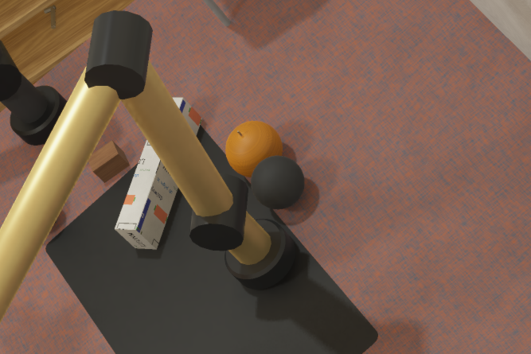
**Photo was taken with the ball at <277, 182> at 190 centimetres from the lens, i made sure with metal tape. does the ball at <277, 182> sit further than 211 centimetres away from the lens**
No

